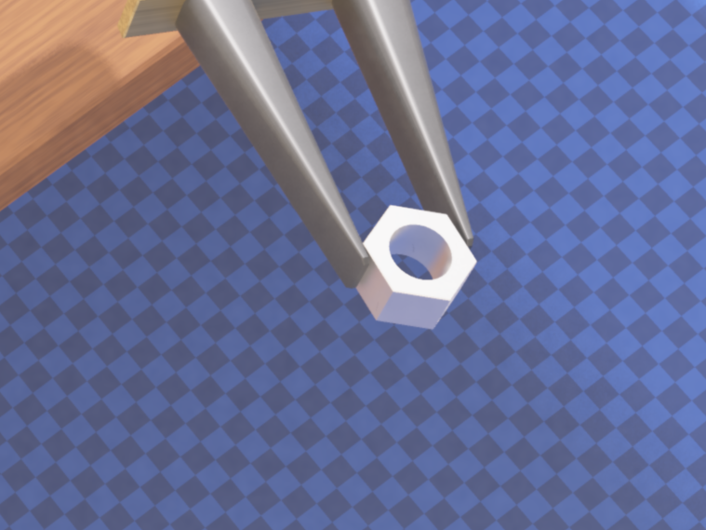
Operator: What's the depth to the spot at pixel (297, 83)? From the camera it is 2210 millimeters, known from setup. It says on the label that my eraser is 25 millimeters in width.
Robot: 2210 millimeters.
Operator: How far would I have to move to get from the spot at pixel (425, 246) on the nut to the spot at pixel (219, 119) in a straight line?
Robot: 1109 millimeters.
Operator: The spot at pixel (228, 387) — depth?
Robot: 2121 millimeters.
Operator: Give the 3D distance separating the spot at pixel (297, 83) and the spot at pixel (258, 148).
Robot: 1099 millimeters.
